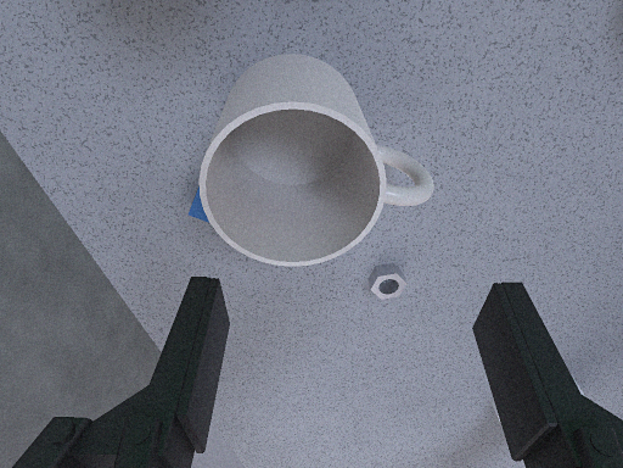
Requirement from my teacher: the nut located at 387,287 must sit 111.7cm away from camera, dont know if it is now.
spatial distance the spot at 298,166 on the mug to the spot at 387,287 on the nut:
13.3cm.
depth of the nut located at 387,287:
34.3cm.
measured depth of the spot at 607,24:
23.7cm.
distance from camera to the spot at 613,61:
25cm.
